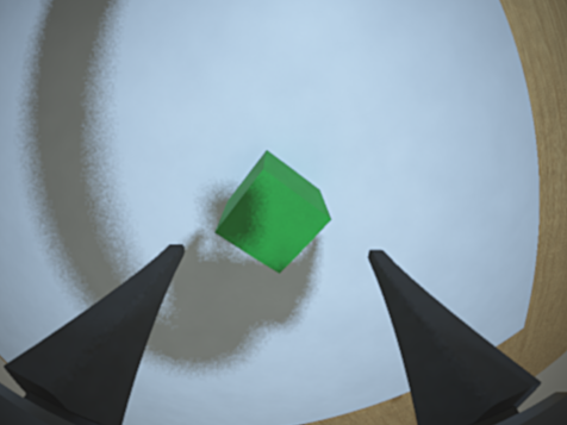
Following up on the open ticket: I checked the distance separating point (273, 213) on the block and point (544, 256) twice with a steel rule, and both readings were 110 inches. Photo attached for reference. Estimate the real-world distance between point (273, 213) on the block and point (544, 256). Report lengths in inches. 110 inches
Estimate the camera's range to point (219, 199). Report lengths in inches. 10.7 inches
